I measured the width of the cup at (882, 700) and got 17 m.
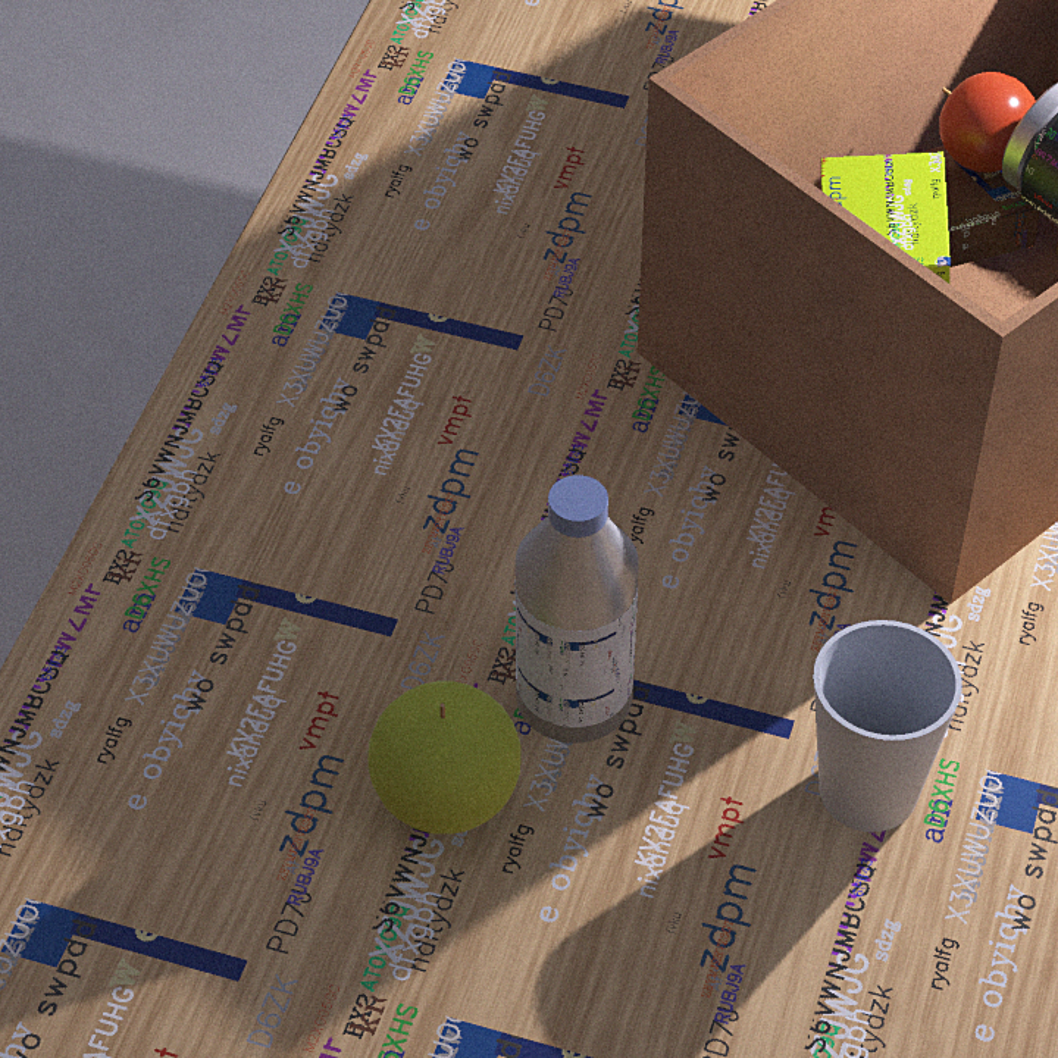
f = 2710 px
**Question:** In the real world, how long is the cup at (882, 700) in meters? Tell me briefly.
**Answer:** Around 0.11 m long.

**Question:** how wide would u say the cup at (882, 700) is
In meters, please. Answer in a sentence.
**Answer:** Roughly 0.07 m. The 17 m figure must have the wrong number or unit.

